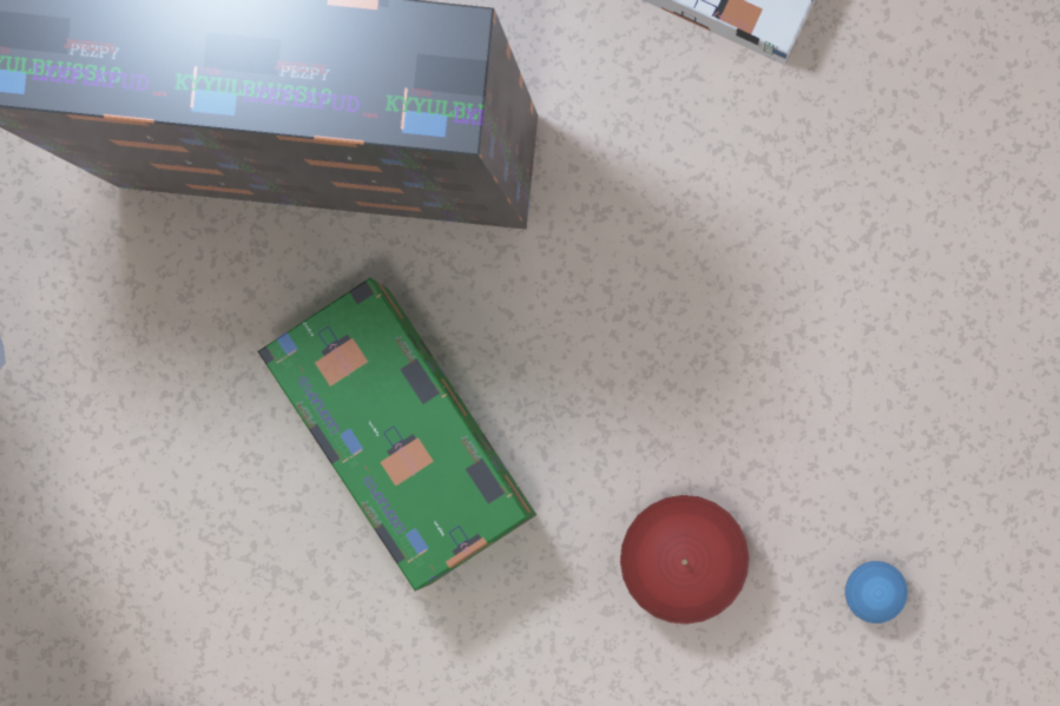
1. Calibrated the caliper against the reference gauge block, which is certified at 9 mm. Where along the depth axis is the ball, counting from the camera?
1215 mm
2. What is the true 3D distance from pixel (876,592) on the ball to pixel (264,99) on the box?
406 mm
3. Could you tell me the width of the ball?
29 mm
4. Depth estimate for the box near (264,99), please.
958 mm
